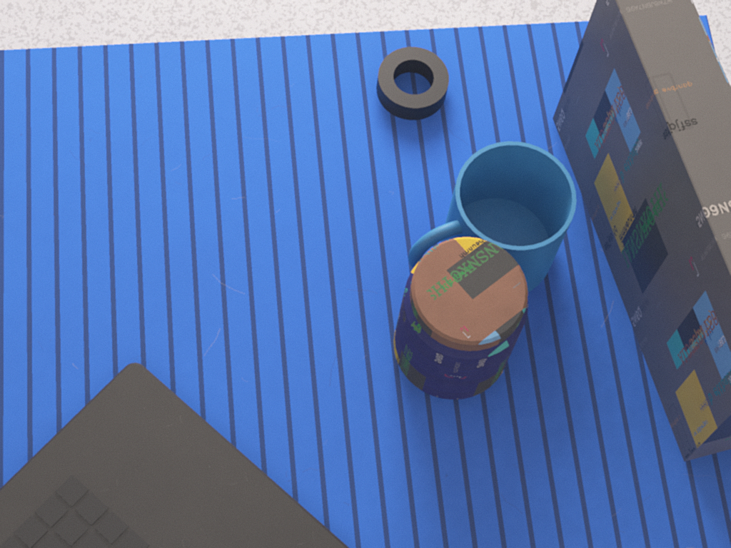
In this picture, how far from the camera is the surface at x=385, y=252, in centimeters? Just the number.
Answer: 104
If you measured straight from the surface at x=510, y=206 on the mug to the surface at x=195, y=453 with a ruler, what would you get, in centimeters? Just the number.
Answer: 31
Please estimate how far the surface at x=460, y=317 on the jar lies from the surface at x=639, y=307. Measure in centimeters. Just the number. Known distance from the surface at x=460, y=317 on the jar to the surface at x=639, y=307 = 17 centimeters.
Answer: 17
